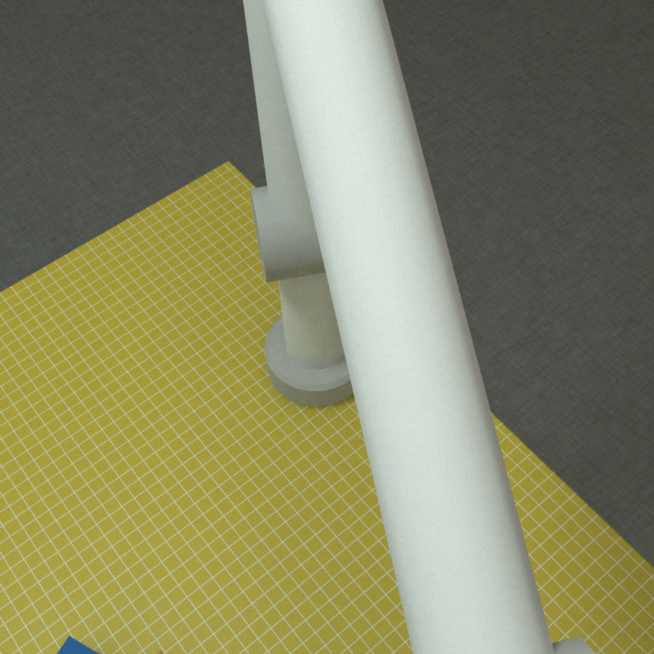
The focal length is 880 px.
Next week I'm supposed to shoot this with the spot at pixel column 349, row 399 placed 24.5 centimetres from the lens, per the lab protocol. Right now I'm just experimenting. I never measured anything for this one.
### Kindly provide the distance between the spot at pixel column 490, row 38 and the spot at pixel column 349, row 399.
171.1 centimetres.

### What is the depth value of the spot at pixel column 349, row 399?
77.3 centimetres.

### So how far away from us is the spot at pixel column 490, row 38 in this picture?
223.6 centimetres.

